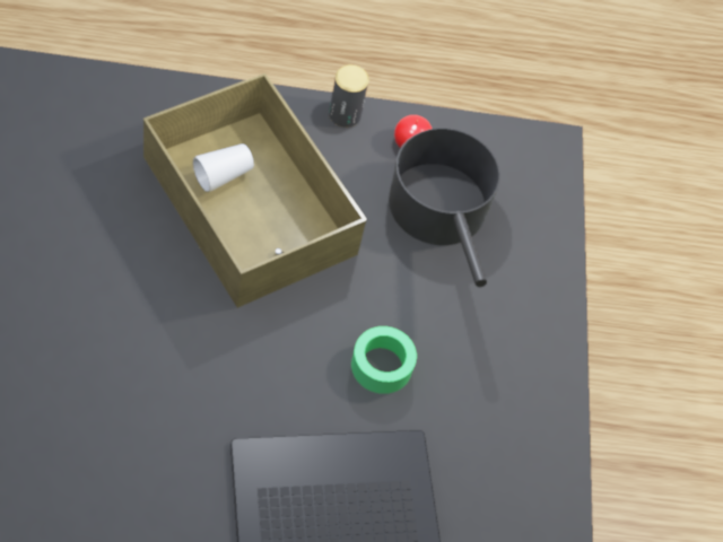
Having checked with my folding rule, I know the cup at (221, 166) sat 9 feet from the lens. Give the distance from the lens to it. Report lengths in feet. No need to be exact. It's 9 feet away.
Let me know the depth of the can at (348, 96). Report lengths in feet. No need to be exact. It's 9 feet away.
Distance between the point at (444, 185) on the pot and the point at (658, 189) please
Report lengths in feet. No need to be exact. 4 feet
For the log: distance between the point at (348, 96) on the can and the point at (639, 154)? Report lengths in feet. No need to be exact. It comes to 4 feet.
